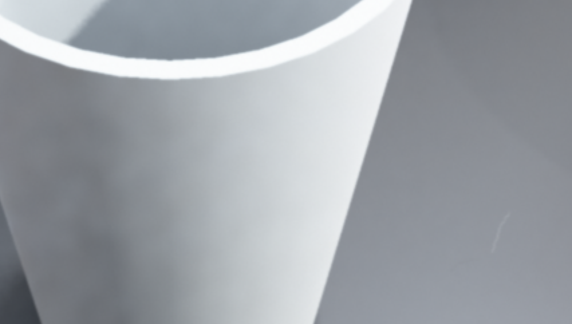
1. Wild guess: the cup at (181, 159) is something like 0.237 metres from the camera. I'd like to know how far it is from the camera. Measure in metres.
0.206
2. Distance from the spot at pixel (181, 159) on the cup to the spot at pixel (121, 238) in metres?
0.022
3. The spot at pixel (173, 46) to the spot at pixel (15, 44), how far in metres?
0.079
